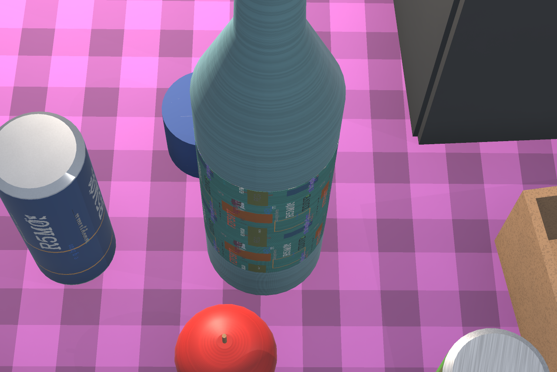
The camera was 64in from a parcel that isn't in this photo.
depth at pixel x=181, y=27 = 27.6in.
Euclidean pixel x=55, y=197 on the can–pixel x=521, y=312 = 11.6in.
